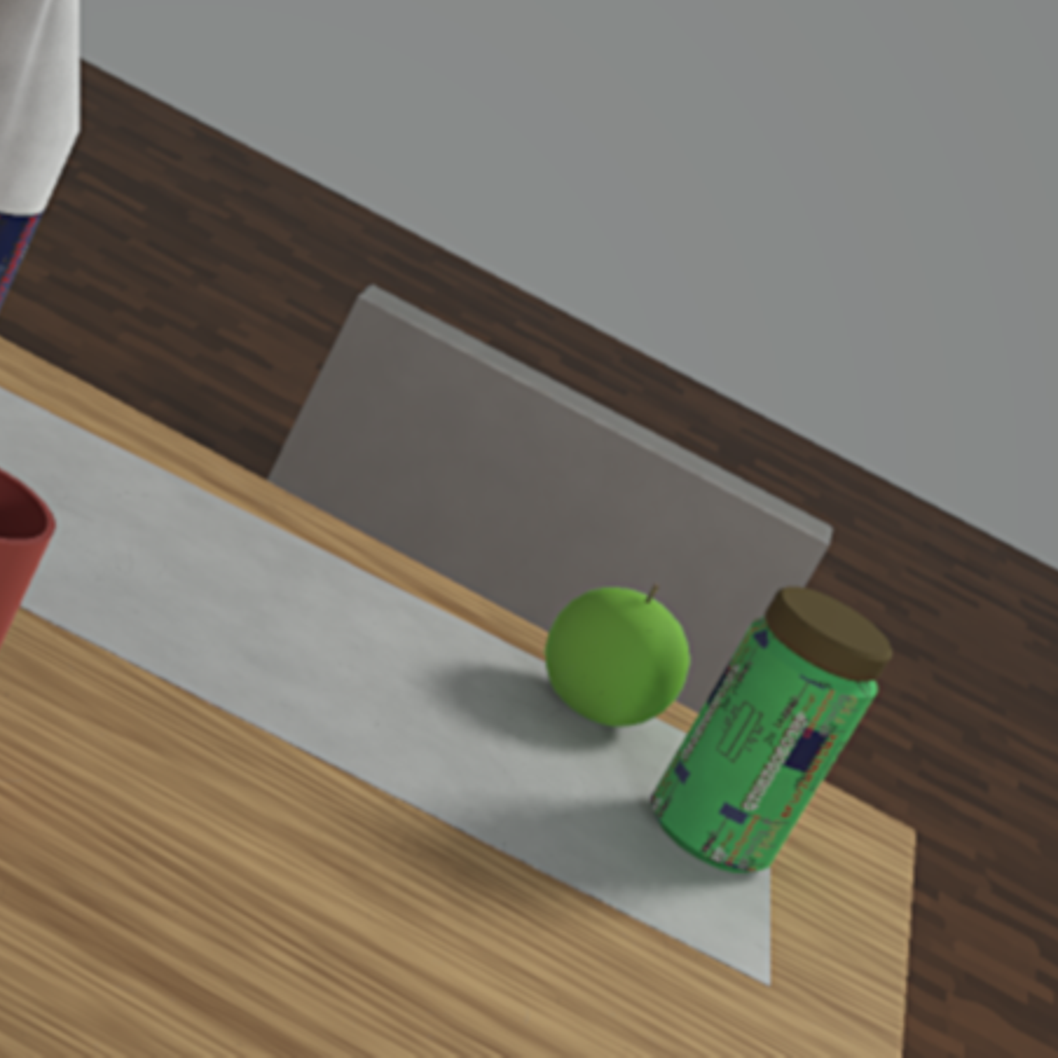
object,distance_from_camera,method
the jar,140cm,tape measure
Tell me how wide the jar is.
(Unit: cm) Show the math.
Depth ≈ 140.0 cm (as stated)
Opposite edges: (711, 695), (829, 766)
Size in the image = √((829 − 711)² + (766 − 695)²) = 138 px
Focal length ≈ 2770 px
Actual size = depth × size in the image / focal length = 140.0 × 138 / 2770 = 7.0 cm
